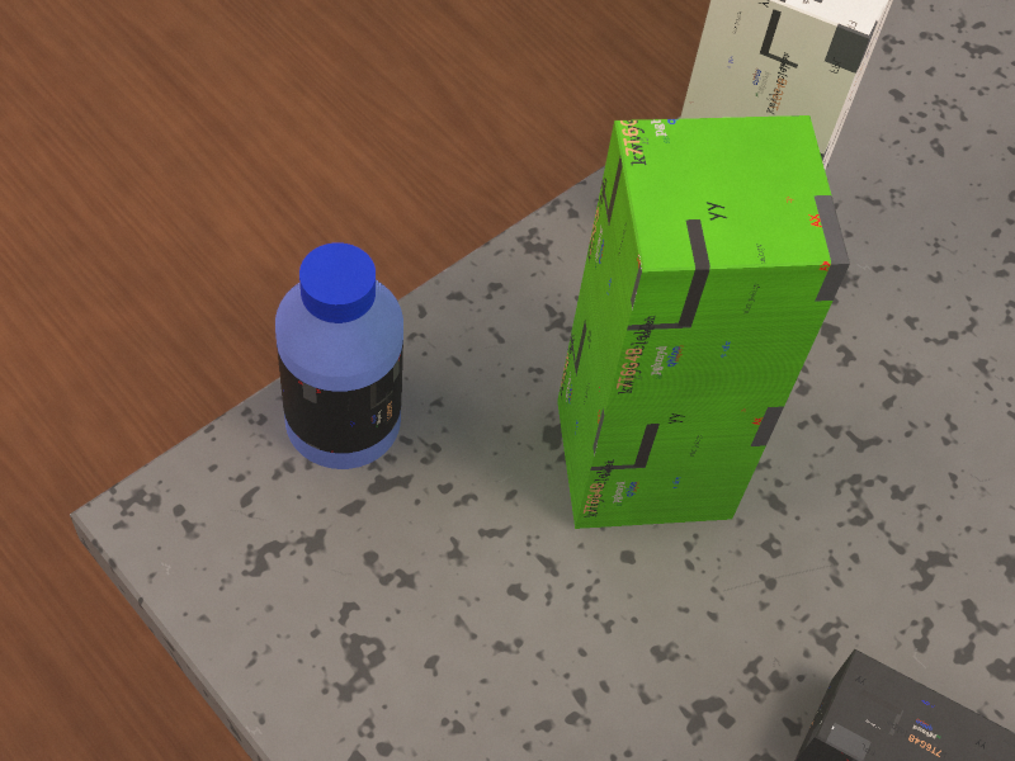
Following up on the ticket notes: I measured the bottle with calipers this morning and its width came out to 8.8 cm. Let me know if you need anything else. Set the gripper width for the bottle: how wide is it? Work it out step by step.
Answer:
Physical size = 8.8 cm, as given
There's nothing to calculate: the width is 8.8 cm.
